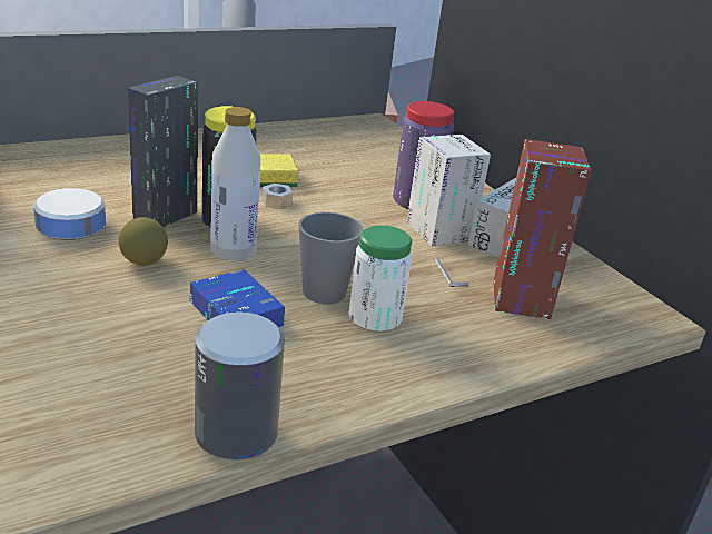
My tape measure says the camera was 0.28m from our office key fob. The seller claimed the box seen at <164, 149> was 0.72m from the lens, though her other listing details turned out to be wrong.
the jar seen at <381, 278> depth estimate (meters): 0.84
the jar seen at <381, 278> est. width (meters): 0.06
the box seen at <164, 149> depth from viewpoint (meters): 0.99
